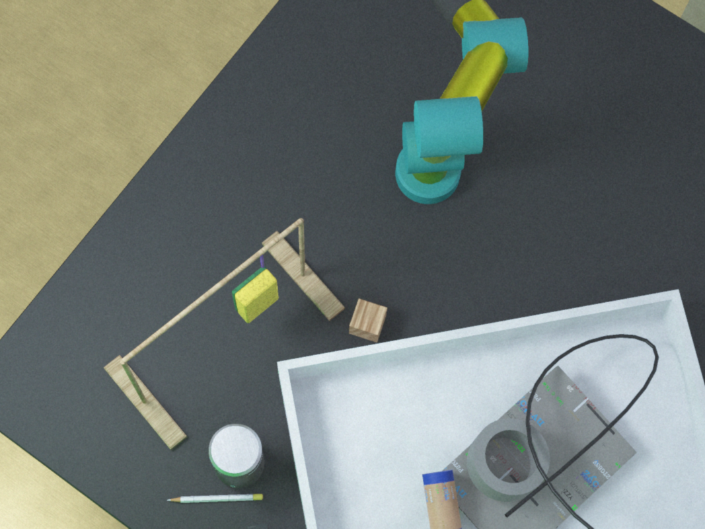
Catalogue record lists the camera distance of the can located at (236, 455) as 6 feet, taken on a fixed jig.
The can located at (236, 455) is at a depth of 6 feet.
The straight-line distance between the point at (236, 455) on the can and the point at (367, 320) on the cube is 1 foot.
